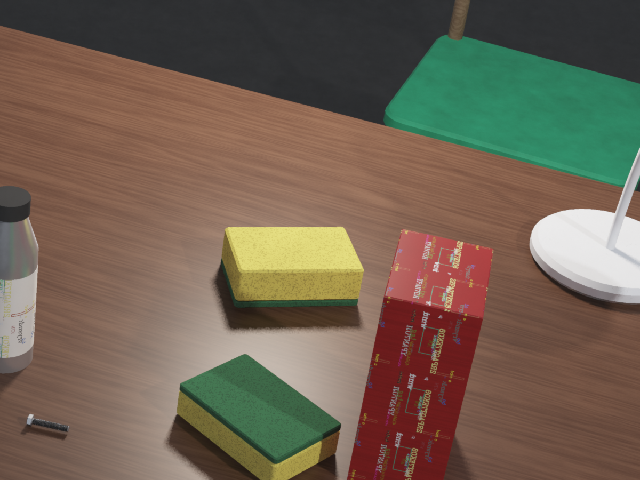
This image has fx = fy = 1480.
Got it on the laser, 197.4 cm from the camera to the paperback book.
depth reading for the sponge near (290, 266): 124.7 cm.
